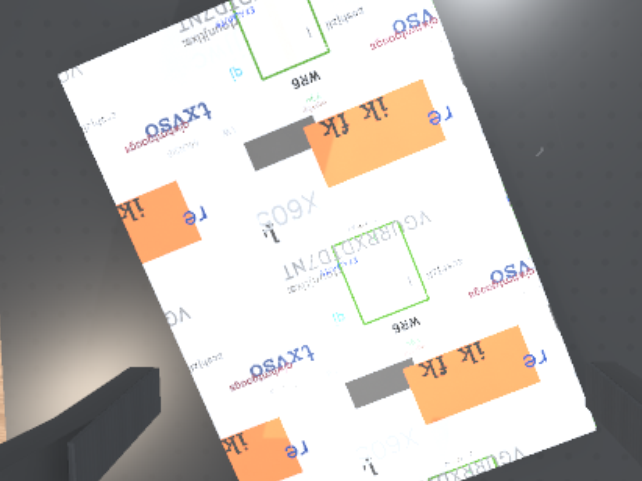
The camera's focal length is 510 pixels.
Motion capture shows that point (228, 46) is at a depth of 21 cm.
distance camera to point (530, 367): 21.2 cm
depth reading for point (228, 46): 21 cm
